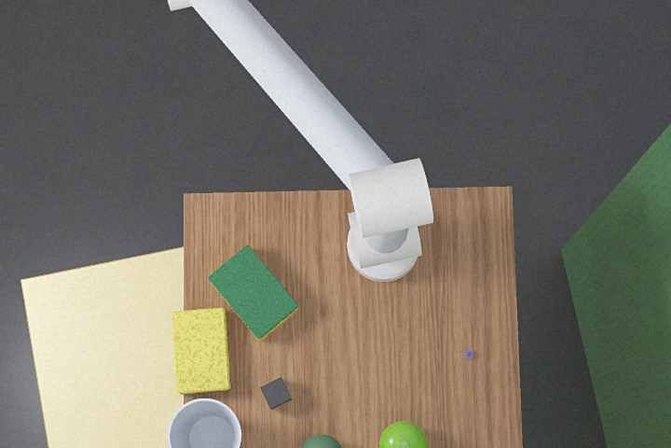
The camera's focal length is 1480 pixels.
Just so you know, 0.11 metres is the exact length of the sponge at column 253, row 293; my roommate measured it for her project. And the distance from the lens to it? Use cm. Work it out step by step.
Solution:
Actual size = 11.0 cm, as given
Opposite edges: (227, 261), (280, 324)
Size in the image = √((280 - 227)² + (324 - 261)²) = 82 px
Depth = focal length × actual size / size in the image = 1480 × 11.0 / 82 = 198.5 cm
